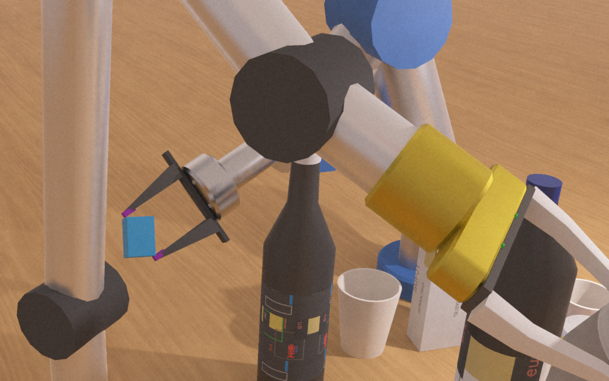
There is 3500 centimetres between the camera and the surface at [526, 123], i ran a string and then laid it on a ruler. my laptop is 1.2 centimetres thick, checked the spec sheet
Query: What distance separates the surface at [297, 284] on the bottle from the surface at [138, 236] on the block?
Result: 21.4 centimetres
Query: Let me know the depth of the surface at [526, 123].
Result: 3500 centimetres can't be right. It looks like about 181.7 centimetres.
